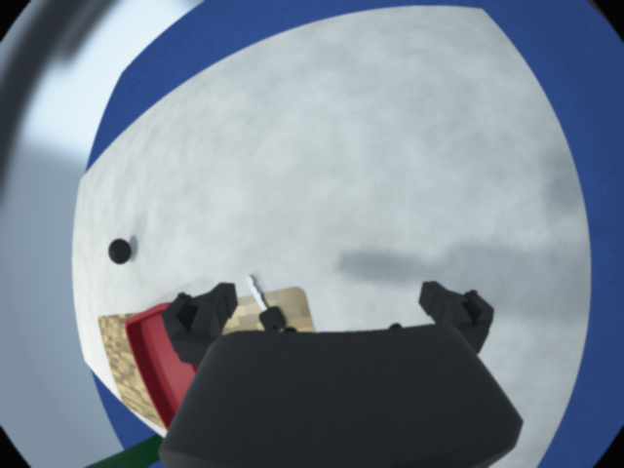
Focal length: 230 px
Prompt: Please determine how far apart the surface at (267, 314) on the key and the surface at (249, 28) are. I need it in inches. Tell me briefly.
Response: It comes to 92 inches.

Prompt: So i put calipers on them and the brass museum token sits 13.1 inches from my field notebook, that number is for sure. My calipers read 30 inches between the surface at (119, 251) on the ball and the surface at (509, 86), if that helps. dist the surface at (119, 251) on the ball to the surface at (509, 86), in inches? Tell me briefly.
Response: 30 inches

